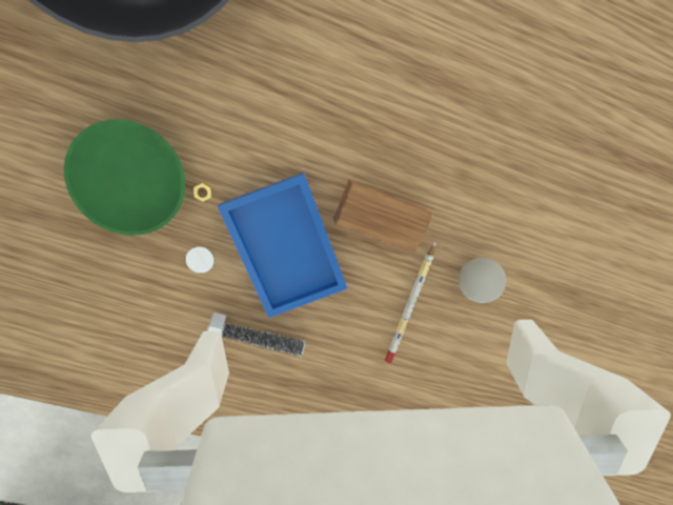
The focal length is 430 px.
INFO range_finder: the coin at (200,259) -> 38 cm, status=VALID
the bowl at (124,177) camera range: 35.1 cm.
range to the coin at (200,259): 38 cm.
